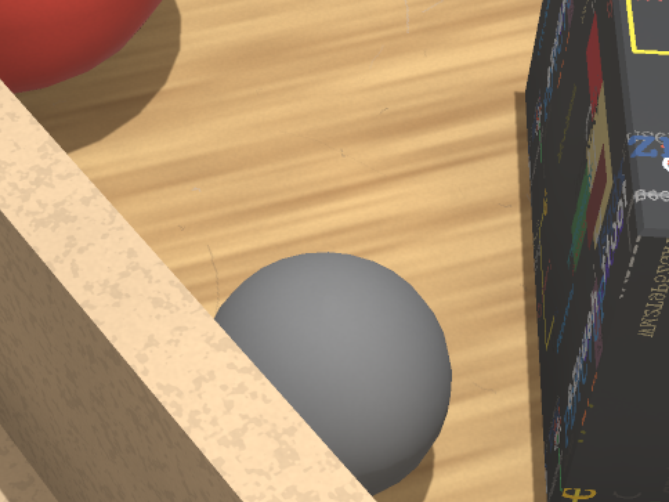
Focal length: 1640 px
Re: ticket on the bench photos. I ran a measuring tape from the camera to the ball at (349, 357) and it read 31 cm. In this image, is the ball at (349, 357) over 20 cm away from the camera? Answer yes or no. yes
